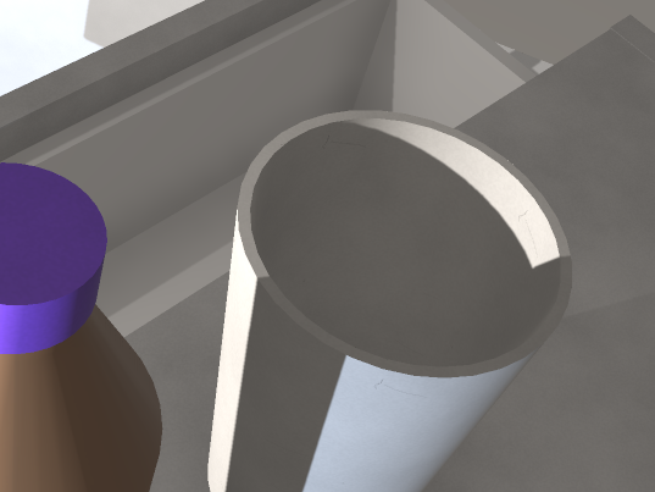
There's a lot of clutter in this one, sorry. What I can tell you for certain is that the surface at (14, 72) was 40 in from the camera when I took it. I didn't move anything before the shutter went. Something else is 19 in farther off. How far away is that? 59 in
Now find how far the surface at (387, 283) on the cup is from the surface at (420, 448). about 2.5 in
